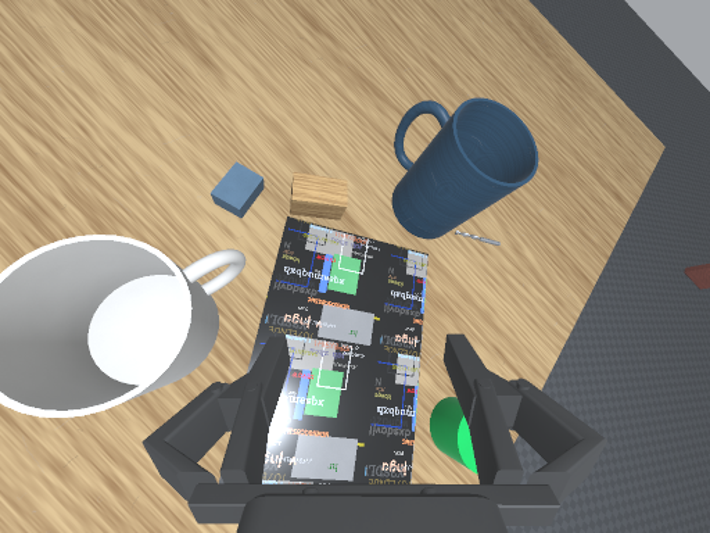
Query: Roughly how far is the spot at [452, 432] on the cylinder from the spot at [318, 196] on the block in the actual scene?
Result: 234 mm.
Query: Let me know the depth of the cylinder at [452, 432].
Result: 227 mm.
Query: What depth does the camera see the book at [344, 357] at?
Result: 230 mm.
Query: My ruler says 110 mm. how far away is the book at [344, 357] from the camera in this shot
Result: 110 mm.
